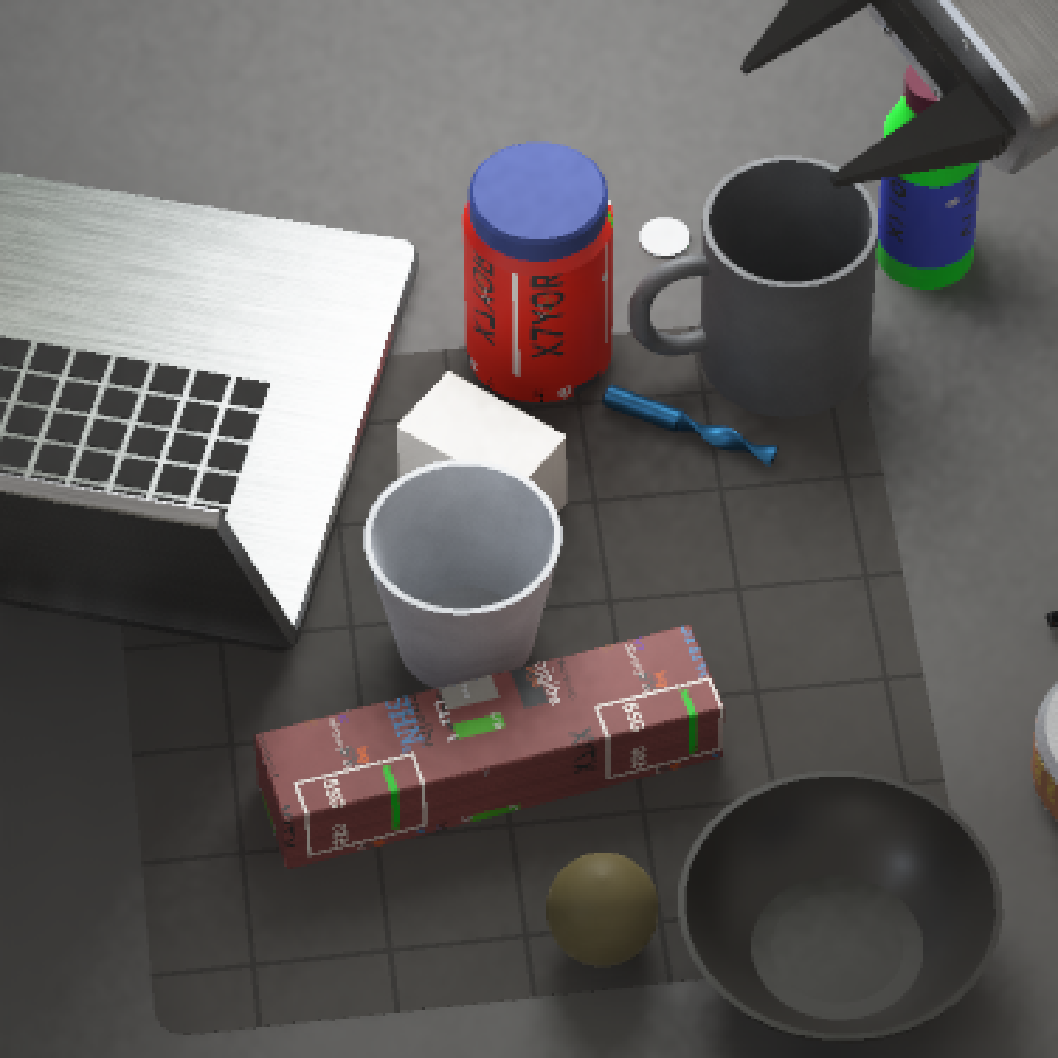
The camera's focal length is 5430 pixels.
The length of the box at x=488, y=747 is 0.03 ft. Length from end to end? 0.03 ft can't be right. It looks like about 0.7 ft.
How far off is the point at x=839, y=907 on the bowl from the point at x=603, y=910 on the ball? 0.4 ft
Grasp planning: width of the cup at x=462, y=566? 0.3 ft
